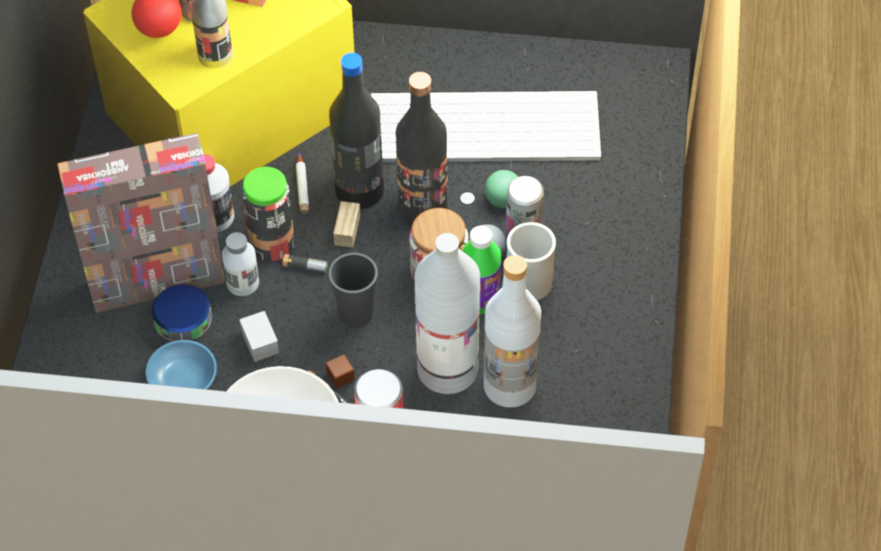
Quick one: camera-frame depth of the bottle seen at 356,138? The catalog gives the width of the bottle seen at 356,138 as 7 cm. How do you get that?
Actual size ≈ 7.0 cm (given)
Edges: (330, 132), (380, 129)
Size in pixels = sqrt((380 - 330)^2 + (132 - 129)^2) = 50 px
Focal length ≈ 1980 px
Depth = focal length * actual size / size in pixels = 1980 * 7.0 / 50 = 277.2 cm
